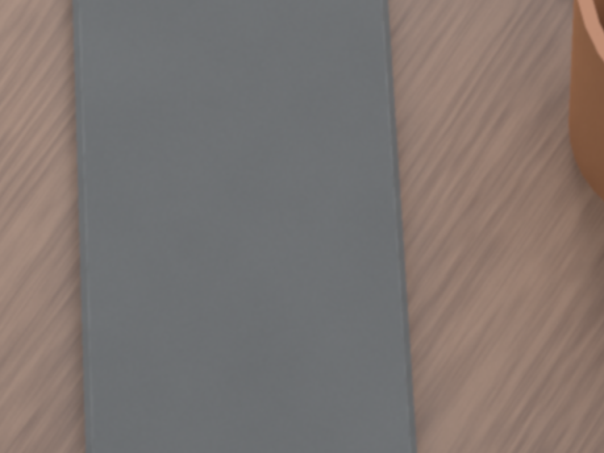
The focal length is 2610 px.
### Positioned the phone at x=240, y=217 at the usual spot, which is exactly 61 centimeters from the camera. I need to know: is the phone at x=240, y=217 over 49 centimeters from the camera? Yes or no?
yes

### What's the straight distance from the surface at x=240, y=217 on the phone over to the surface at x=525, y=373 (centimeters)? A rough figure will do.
8

